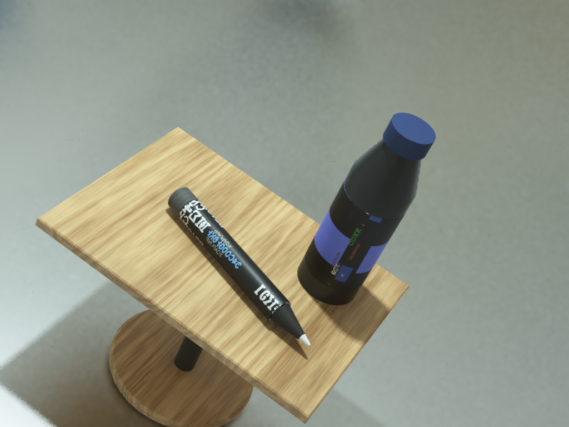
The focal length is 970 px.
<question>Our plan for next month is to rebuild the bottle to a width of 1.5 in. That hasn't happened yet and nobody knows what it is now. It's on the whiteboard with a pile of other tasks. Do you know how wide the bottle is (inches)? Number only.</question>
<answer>1.7</answer>
